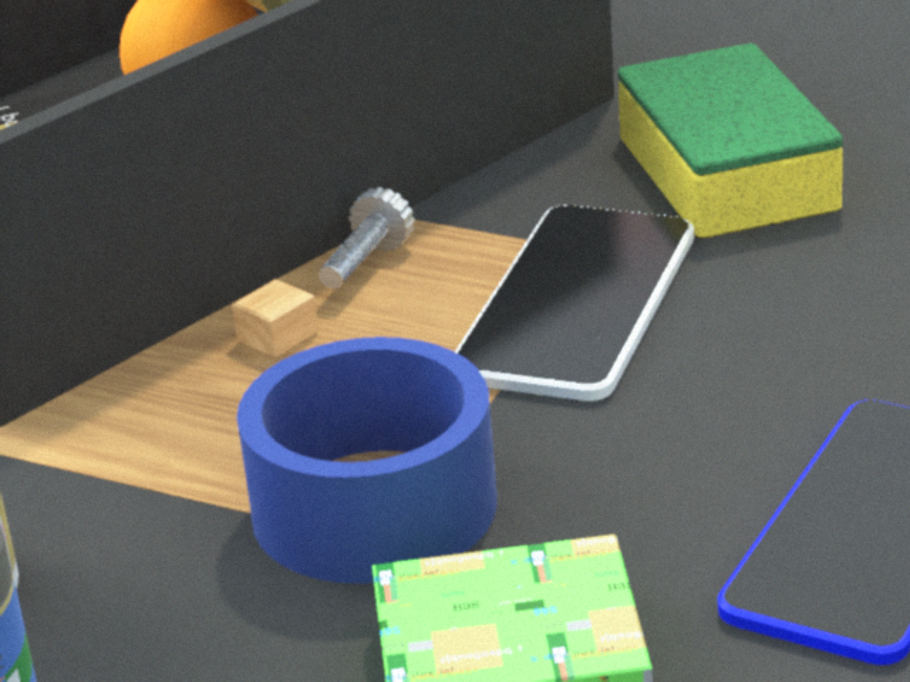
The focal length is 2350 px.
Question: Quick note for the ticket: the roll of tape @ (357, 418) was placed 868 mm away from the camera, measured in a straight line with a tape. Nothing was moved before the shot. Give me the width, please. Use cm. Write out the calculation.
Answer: Depth: about 86.8 cm (your figure)
Edge pixels: (246, 476), (493, 441)
Span in the image = sqrt((493 - 246)^2 + (476 - 441)^2) = 249 px
Real span = depth * span in the image / focal length = 86.8 * 249 / 2350 = 9.2 cm
